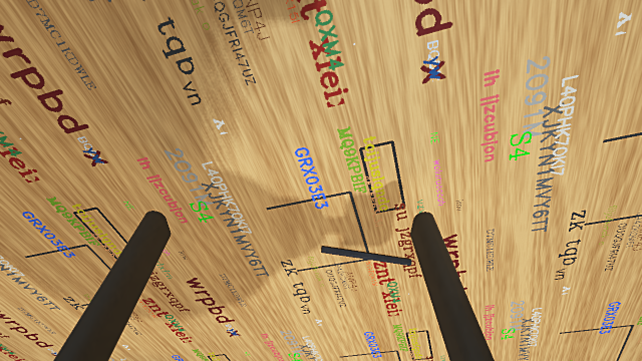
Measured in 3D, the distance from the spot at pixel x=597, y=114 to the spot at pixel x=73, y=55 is 20.6 cm.
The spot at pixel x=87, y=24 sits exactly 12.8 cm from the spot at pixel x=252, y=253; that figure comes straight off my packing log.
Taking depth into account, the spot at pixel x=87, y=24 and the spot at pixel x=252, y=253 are 12.8 cm apart.
